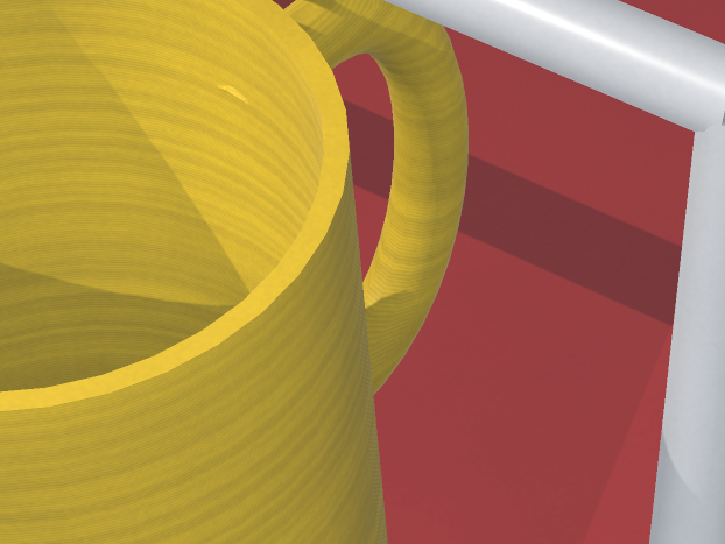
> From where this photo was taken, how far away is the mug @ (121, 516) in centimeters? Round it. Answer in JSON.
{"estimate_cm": 53}
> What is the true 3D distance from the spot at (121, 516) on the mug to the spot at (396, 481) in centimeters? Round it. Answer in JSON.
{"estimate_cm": 19}
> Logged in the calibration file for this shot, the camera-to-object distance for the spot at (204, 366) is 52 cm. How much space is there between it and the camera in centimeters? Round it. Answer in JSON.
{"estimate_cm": 52}
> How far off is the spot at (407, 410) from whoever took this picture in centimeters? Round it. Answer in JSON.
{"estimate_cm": 73}
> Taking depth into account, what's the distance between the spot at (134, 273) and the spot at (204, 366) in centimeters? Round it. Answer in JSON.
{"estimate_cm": 9}
